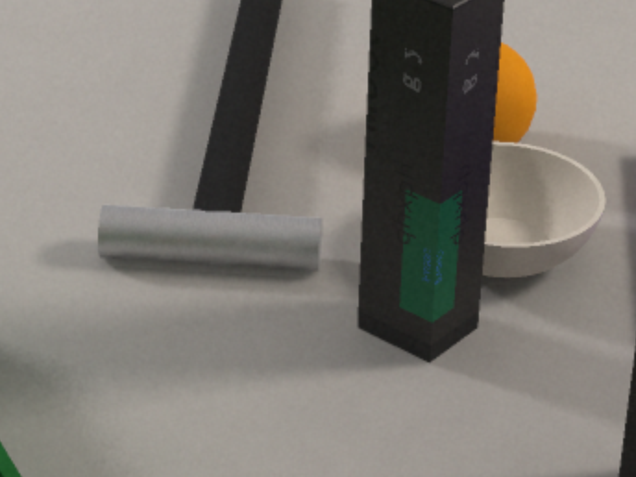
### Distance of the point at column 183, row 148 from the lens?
approximately 1196mm

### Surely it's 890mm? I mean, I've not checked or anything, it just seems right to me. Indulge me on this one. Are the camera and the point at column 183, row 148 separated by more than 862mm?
yes

